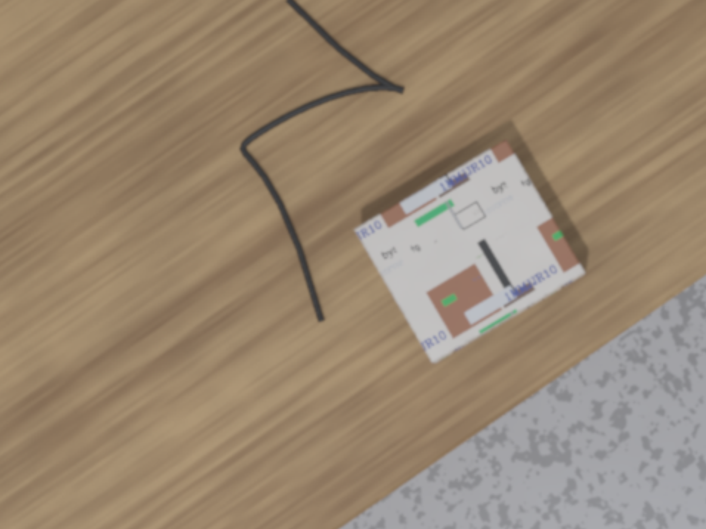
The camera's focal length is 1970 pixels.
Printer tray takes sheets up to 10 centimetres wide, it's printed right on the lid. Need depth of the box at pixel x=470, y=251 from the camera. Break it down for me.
True size ≈ 8.2 cm
Edge pixels: (394, 296), (545, 206)
Size in pixels = √((545 - 394)² + (296 - 206)²) = 176 px
Depth = focal length · true size / size in pixels = 1970 · 8.2 / 176 = 91.8 cm
